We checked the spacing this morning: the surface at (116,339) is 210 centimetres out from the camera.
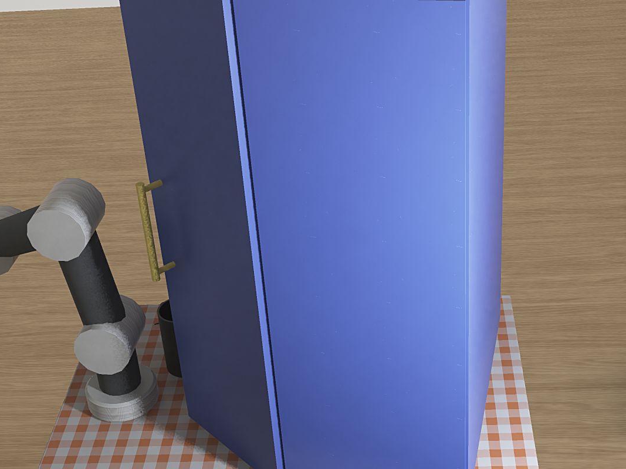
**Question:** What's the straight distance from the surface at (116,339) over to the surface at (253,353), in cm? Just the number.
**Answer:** 35.3

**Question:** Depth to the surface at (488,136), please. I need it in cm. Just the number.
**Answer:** 185.7

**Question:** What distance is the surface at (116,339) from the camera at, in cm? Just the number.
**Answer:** 210

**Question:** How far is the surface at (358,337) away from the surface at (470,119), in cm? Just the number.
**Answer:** 42.5

